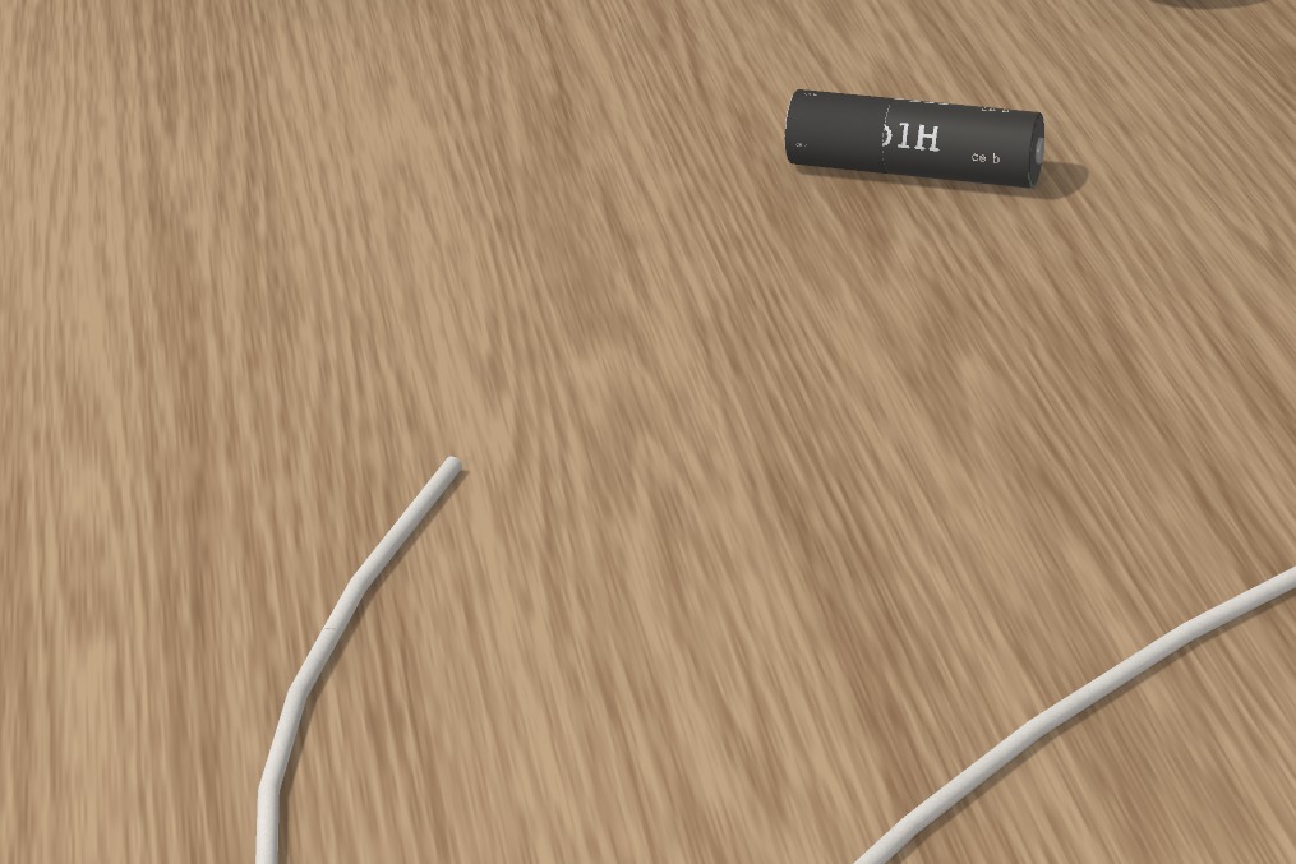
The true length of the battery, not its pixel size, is 73mm.
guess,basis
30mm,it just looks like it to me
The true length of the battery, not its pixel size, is 73mm.
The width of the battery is 20mm.
